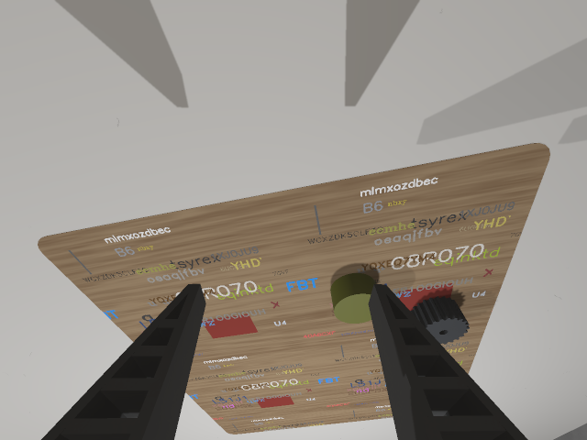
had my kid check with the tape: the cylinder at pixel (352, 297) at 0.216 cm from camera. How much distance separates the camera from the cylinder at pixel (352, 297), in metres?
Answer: About 0.216 m, going by the photo. Is 0.216 cm a typo?
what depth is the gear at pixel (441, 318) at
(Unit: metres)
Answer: 0.236 m
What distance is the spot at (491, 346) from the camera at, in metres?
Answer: 0.309 m
